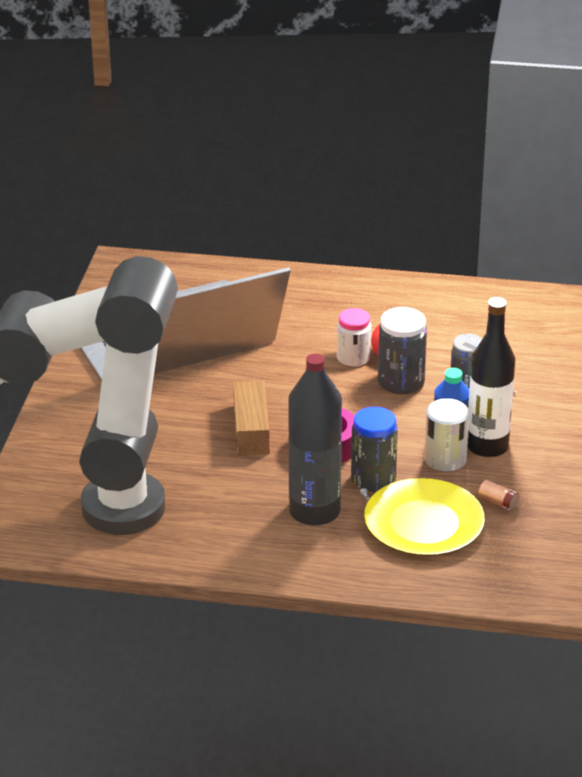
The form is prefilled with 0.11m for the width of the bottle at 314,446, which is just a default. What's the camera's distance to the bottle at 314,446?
The camera depth at the bottle at 314,446 is 3.19m.
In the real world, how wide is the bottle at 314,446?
The physical width of the bottle at 314,446 comes out to 0.09m.
